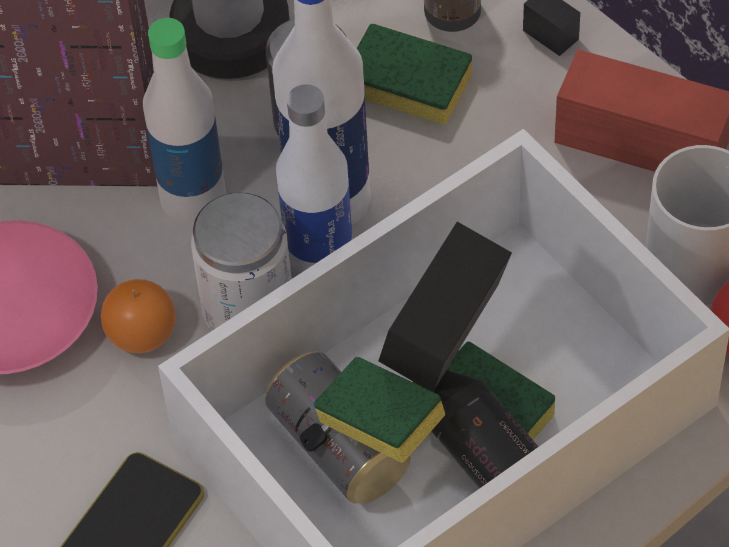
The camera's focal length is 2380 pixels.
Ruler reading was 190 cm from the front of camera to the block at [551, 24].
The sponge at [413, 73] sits 189 cm from the camera.
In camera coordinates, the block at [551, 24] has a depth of 190 cm.
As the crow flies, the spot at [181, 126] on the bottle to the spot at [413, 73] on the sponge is 23 cm.
